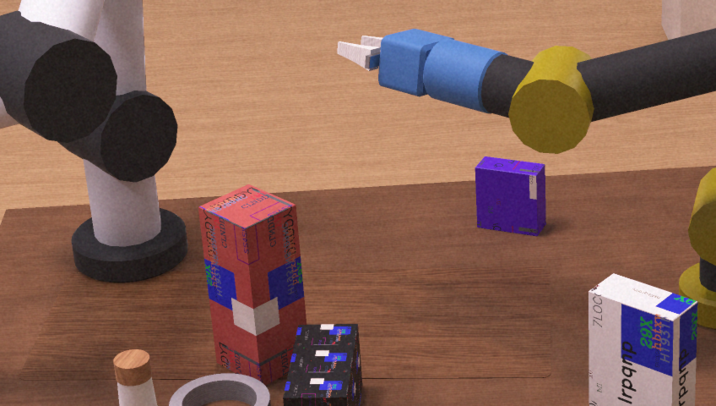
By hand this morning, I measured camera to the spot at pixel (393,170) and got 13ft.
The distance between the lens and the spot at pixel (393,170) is 13ft.
